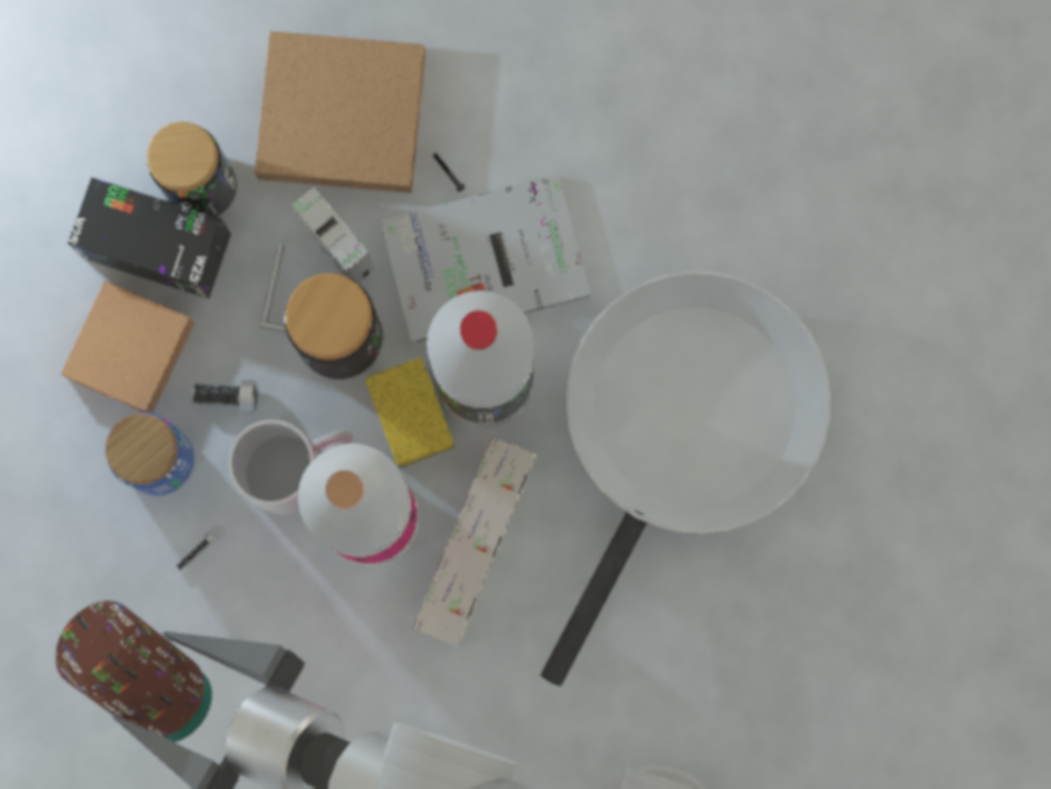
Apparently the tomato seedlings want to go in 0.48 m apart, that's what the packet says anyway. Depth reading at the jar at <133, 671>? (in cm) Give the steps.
Physical span ≈ 7.1 cm
Edge pixels: (105, 710), (163, 637)
Span in pixels = √((163 − 105)² + (710 − 637)²) = 93 px
Focal length ≈ 2250 px
Depth = focal length × physical span ÷ span in pixels = 2250 × 7.1 ÷ 93 = 171.8 cm
